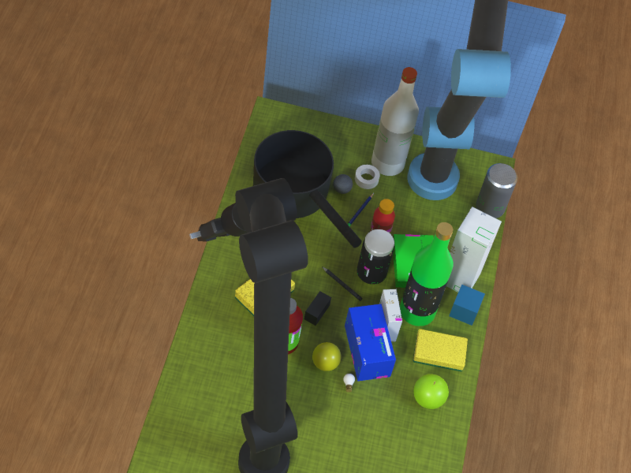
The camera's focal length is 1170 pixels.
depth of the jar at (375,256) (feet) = 7.7
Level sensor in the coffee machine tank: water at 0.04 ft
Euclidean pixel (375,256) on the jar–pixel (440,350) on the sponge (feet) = 0.7
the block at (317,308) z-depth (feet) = 7.8
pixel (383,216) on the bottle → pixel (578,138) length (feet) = 5.4
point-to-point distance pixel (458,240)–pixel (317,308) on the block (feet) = 1
